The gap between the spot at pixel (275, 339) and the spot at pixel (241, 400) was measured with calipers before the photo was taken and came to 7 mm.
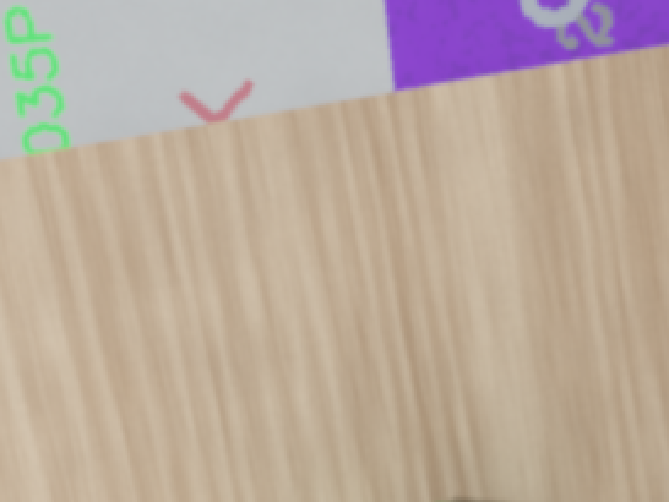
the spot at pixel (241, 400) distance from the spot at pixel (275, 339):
7 mm
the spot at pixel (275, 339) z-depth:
100 mm
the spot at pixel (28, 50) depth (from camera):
102 mm
